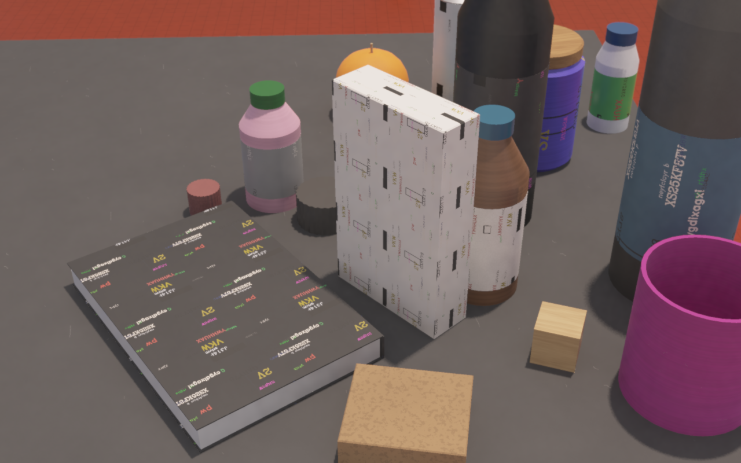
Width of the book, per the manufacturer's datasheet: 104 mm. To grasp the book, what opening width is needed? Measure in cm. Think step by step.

Actual span = 10.4 cm (as stated)
There's nothing to calculate: the width is 10.4 cm.
